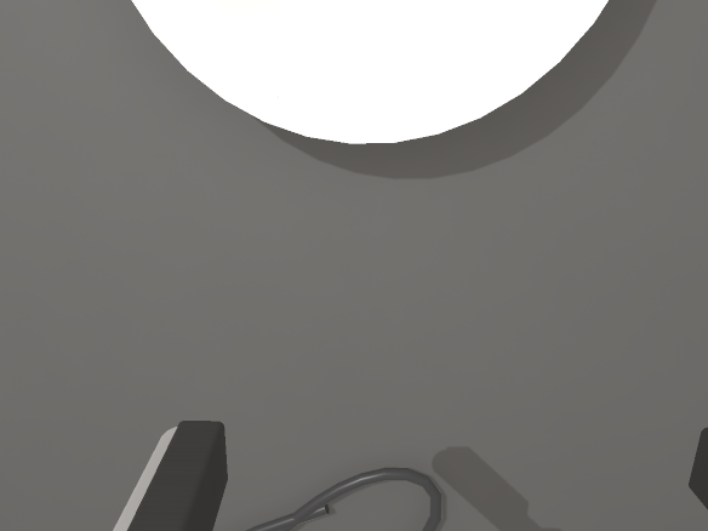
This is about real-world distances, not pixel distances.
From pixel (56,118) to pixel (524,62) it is 15.9cm.
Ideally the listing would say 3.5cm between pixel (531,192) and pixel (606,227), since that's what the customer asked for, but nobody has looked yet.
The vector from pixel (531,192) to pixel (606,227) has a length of 3.2cm.
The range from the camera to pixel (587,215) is 21.2cm.
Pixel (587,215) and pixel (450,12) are 8.8cm apart.
